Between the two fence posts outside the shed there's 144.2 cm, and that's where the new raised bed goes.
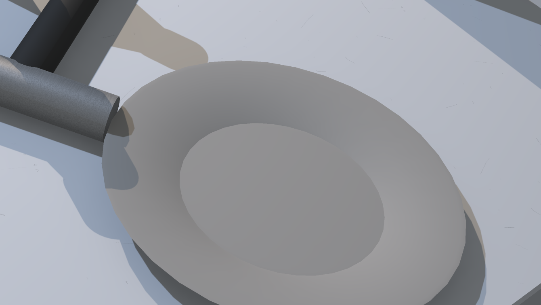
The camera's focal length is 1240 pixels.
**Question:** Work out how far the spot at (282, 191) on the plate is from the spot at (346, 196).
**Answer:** about 3.7 cm

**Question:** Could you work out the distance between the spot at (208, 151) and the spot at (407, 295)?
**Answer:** about 14.1 cm

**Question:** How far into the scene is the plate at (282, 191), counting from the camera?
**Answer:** about 69 cm

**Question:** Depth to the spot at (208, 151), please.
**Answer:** about 69.8 cm

